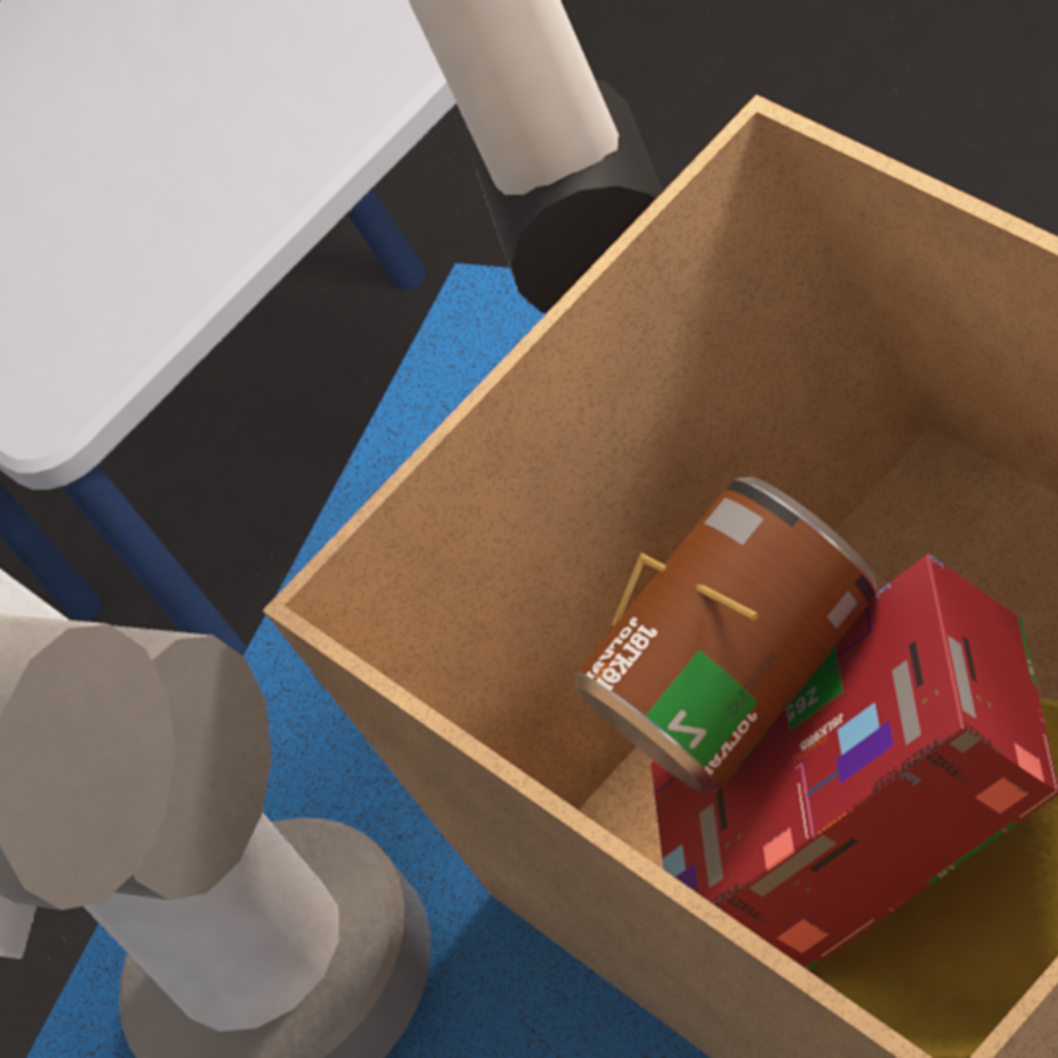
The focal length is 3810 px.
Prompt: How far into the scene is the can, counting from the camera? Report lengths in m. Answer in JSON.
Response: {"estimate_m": 1.49}

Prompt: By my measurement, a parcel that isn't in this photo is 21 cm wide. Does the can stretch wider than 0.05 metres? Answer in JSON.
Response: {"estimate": true}

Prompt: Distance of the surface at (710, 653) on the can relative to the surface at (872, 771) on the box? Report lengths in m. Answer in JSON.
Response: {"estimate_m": 0.08}

